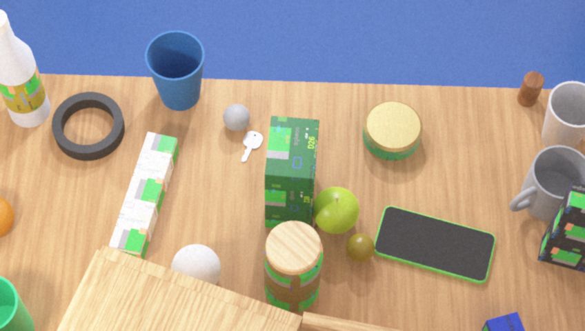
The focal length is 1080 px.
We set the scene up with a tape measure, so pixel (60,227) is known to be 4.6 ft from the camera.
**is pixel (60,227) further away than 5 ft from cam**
Nope

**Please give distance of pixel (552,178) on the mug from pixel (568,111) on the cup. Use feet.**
0.3 ft

